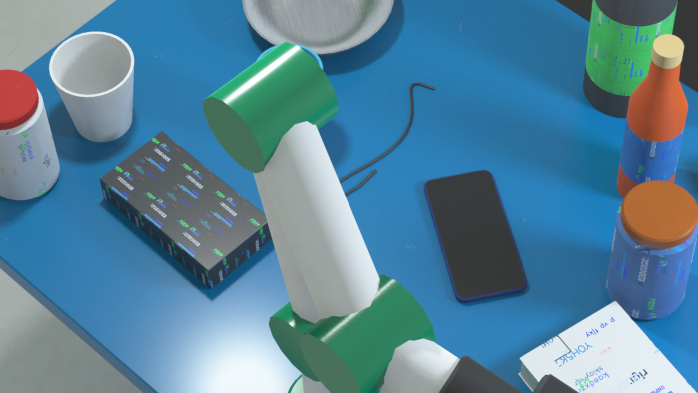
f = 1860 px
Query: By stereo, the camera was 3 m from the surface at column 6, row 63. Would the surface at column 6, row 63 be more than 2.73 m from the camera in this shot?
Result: Yes.
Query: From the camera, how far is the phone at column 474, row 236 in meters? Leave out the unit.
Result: 1.97
